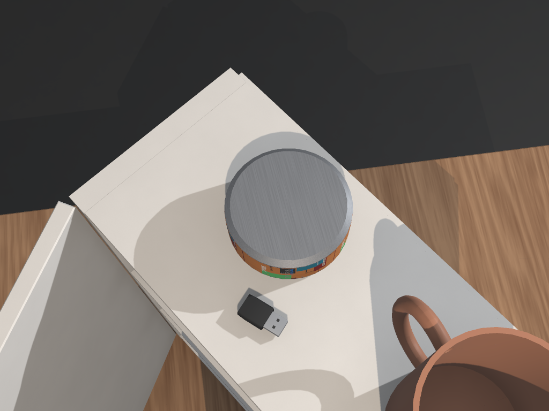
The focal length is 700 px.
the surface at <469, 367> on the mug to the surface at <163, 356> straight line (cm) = 55
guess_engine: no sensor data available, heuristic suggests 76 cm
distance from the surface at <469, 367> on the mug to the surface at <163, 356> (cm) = 55
